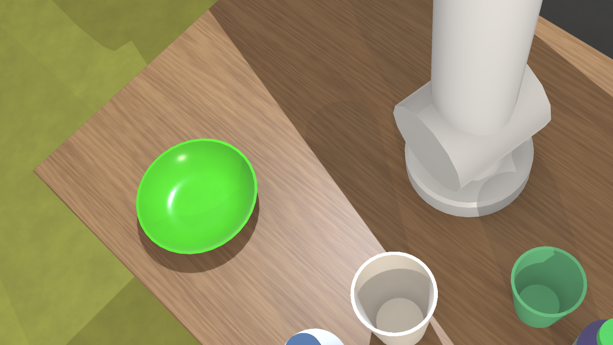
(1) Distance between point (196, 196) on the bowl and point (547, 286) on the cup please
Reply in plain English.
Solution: The direct distance between point (196, 196) on the bowl and point (547, 286) on the cup works out to 15 inches.
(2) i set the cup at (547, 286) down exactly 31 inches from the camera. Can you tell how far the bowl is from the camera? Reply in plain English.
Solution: The scene depth at the bowl is 35 inches.
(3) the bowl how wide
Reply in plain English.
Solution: The bowl has a width of 6 inches.
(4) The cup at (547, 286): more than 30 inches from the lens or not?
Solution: Yes.
